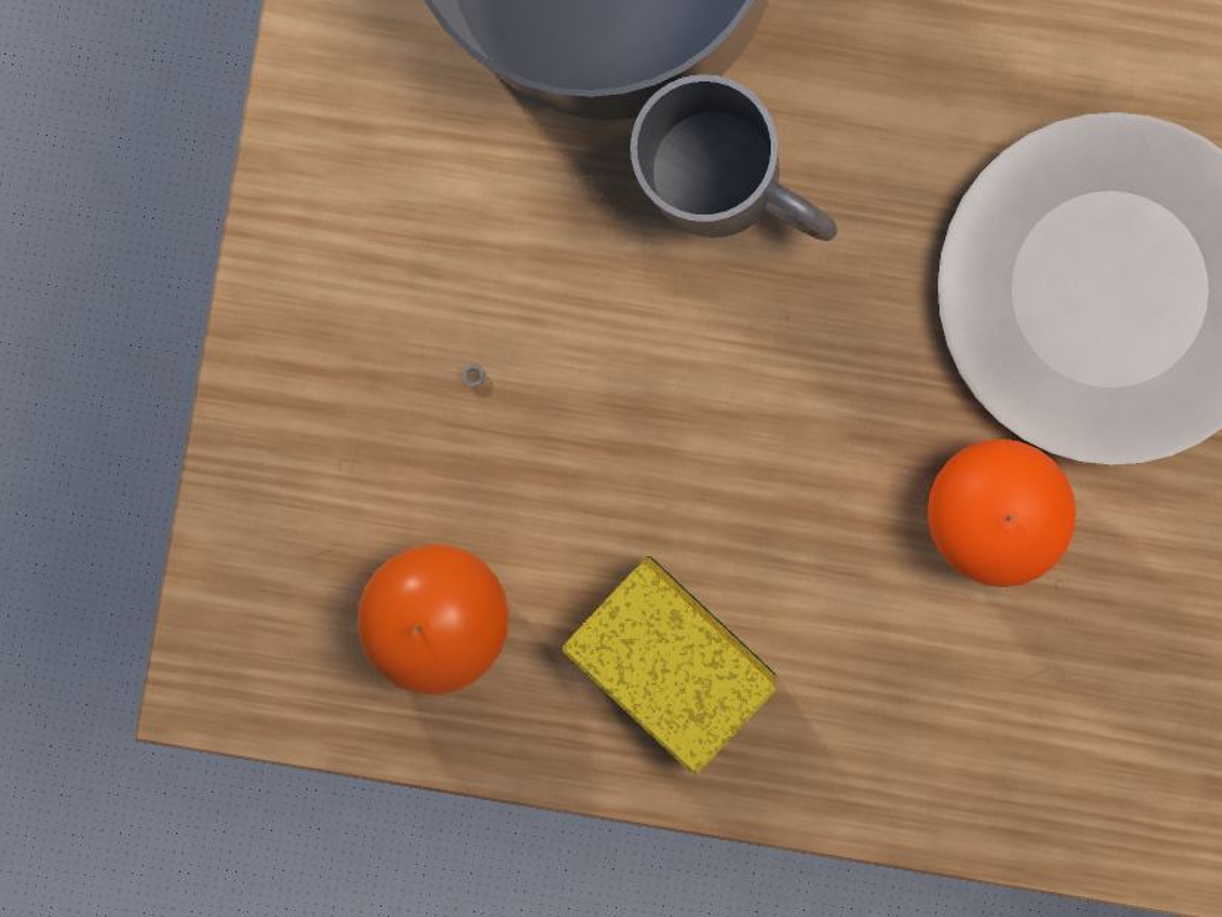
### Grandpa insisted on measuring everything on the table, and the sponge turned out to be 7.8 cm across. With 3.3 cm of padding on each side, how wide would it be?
14.4 cm

